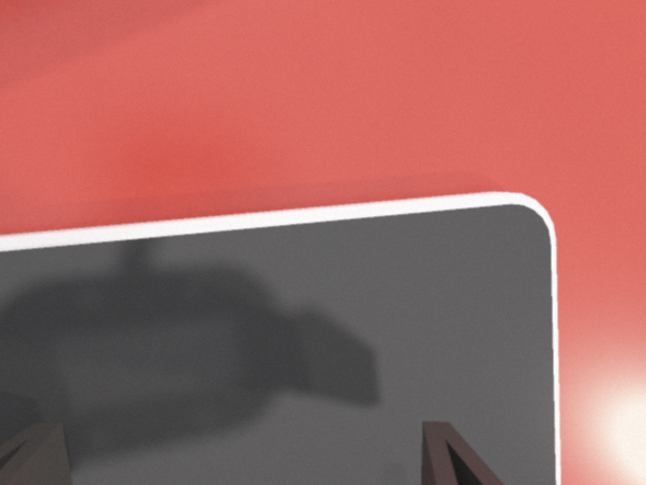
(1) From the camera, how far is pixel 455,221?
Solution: 0.115 m.
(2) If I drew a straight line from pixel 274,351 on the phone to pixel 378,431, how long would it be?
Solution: 0.026 m.
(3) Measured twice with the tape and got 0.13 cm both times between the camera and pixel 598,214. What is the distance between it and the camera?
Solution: I think there's been a mix-up: it looks like 0.131 m, not 0.13 cm.
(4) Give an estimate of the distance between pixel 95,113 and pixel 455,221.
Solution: 0.067 m.
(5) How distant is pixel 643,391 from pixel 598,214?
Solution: 0.042 m.
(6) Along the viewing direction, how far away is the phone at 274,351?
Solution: 0.111 m.
